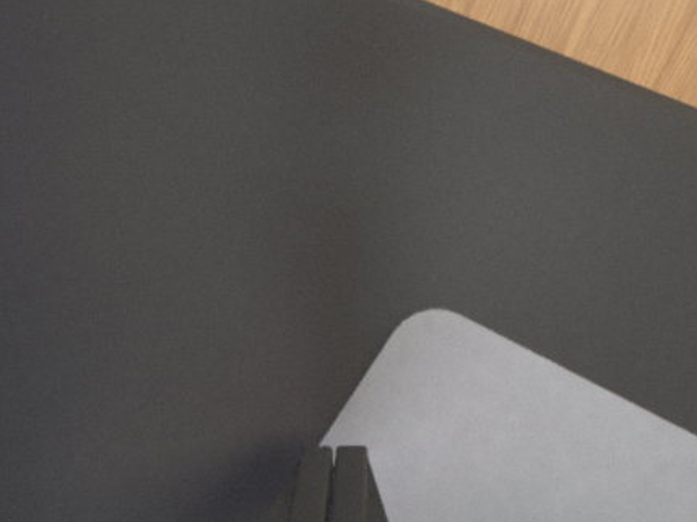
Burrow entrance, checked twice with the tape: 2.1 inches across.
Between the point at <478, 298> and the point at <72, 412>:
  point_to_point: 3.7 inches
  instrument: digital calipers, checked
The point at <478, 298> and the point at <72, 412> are 3.7 inches apart.
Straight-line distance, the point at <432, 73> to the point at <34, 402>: 4.3 inches.
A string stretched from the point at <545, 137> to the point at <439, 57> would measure 0.9 inches.
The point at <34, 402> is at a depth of 4.4 inches.
